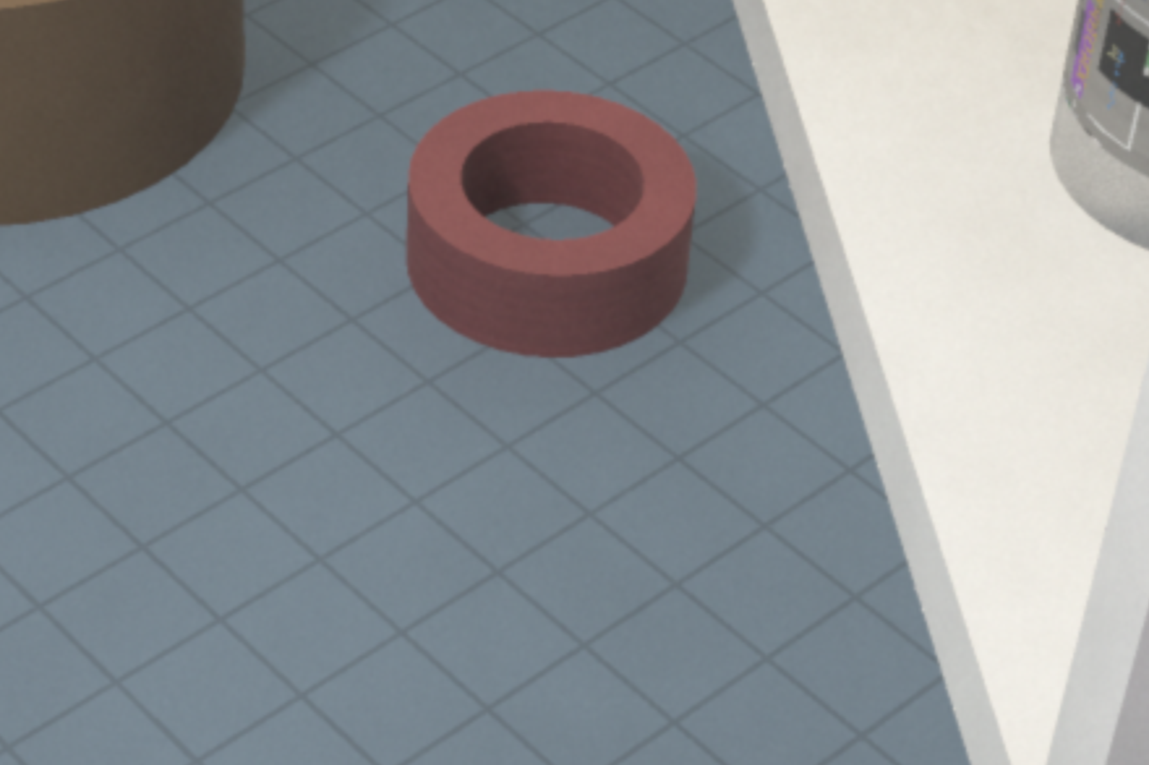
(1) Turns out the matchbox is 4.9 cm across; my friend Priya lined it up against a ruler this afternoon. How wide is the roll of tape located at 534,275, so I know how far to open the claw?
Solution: 4.8 cm
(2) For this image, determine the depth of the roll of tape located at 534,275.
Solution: 51.2 cm
